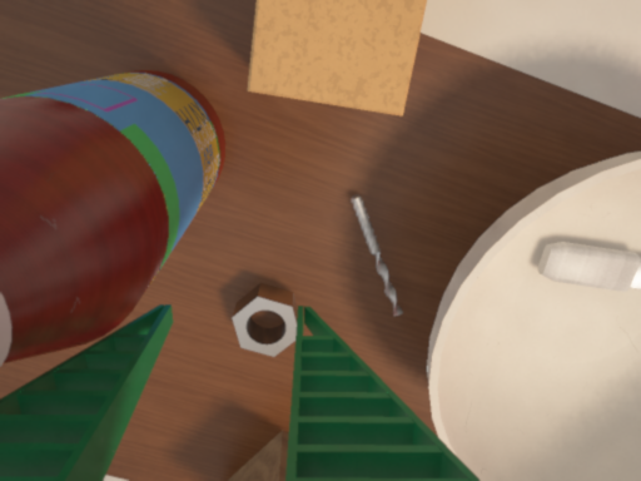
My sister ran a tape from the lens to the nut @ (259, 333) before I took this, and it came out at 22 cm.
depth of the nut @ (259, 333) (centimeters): 22
